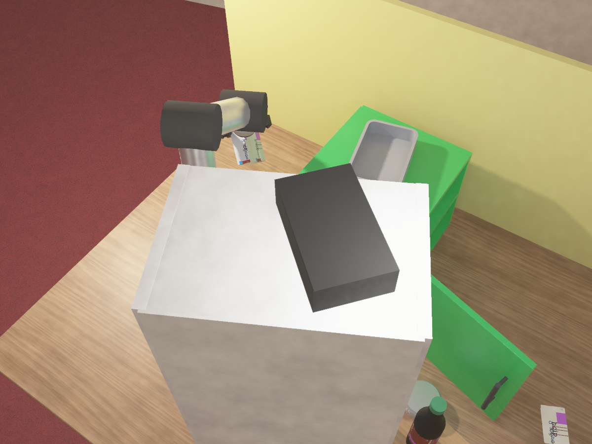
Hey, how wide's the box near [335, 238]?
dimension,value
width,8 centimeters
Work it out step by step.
Physical size = 8.0 cm (from the question)
There's nothing to calculate: the width is 8.0 cm.
